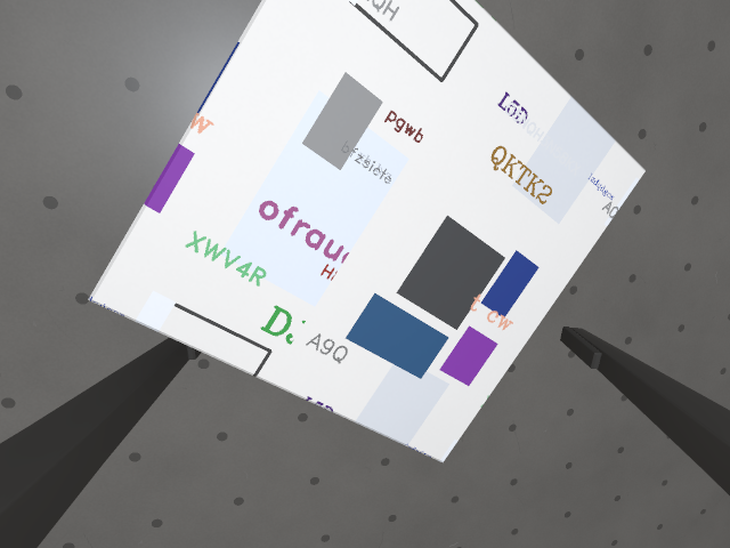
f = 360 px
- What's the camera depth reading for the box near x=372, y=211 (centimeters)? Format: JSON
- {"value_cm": 7.6}
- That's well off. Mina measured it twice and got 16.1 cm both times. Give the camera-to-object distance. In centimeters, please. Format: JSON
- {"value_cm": 16.1}
